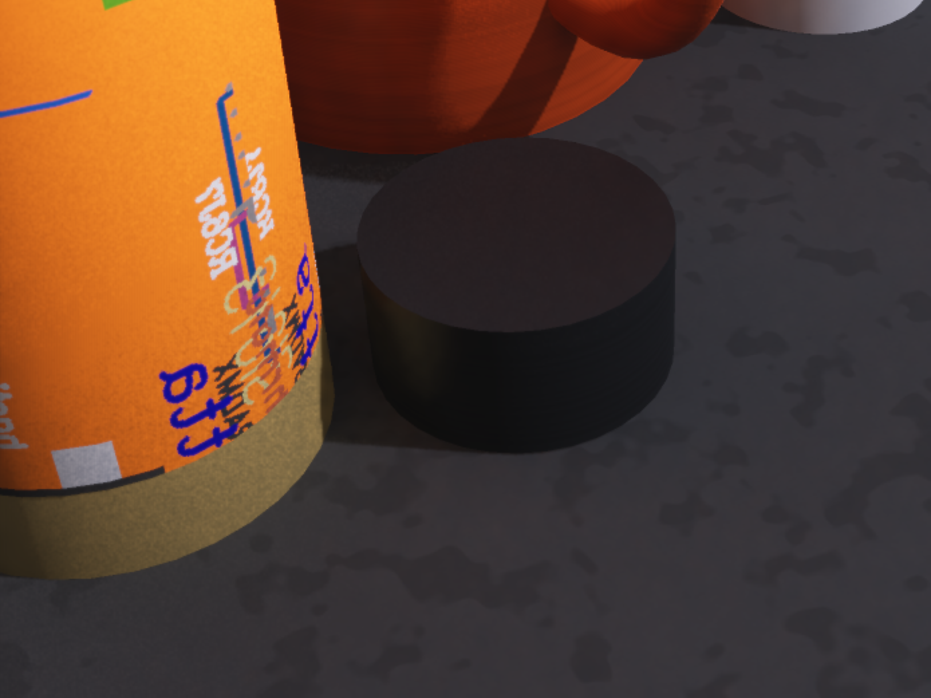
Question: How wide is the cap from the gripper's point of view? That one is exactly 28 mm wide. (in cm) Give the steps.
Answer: Real size = 2.8 cm (from the question)
So the width is 2.8 cm.
